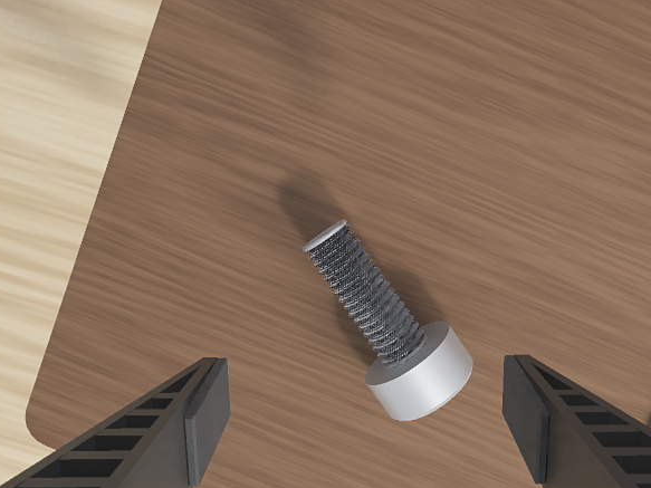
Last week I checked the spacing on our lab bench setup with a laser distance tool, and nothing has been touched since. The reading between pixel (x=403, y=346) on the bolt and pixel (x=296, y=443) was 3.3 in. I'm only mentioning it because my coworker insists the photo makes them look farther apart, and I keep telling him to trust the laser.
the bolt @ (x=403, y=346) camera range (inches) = 9.7
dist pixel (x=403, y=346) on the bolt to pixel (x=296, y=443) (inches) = 3.3
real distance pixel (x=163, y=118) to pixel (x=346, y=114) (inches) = 3.2
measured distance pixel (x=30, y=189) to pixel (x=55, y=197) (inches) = 0.5
